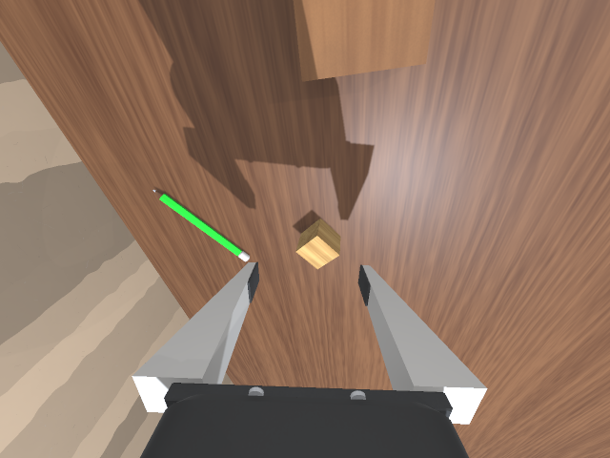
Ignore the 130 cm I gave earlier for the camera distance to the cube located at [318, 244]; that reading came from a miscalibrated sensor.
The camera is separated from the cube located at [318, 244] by 18.9 cm.
